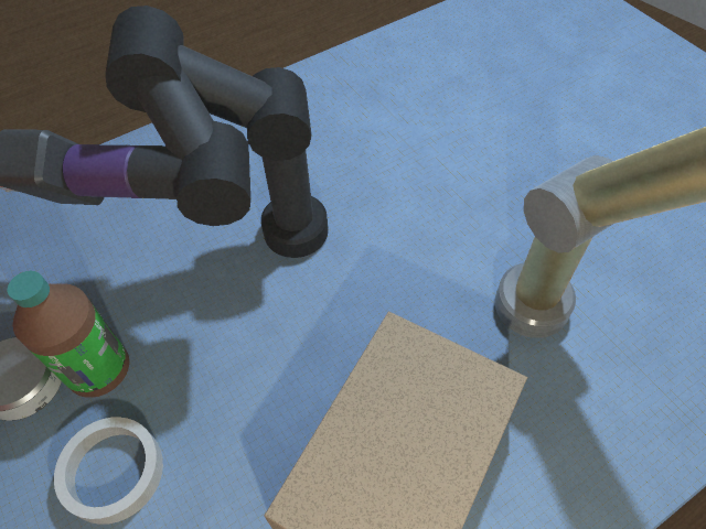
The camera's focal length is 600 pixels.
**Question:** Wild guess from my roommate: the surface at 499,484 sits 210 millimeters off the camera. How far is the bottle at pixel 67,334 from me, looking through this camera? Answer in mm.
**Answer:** about 550 millimeters

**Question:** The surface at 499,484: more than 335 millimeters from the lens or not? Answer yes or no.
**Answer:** yes

